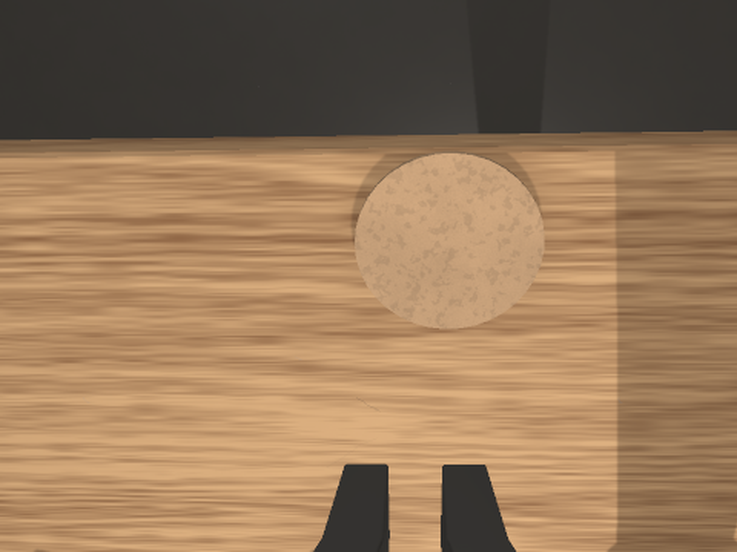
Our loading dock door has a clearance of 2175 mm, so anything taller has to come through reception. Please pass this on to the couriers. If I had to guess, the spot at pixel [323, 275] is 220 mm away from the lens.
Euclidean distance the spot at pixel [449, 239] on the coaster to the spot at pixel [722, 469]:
205 mm
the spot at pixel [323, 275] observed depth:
294 mm
